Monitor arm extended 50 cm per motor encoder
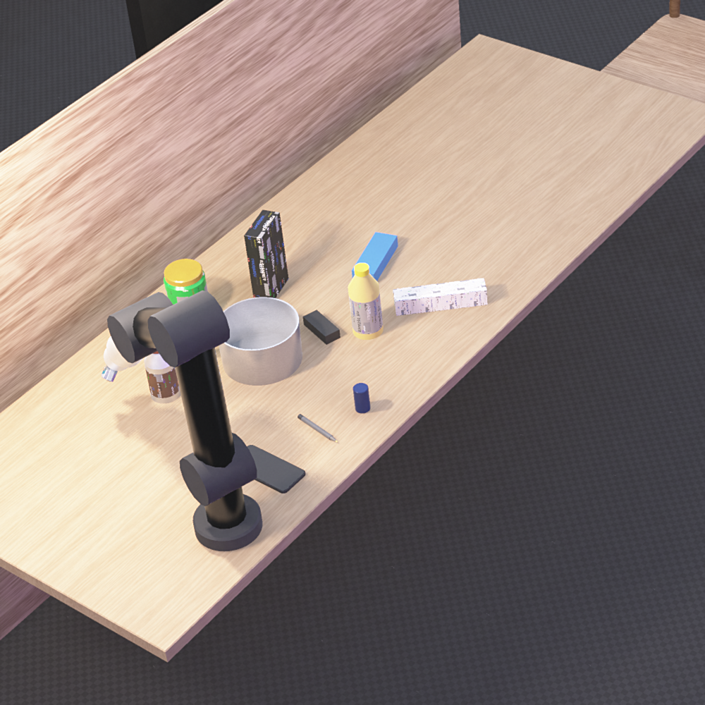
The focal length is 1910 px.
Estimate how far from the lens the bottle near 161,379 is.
379 cm.
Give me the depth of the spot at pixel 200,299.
324 cm.
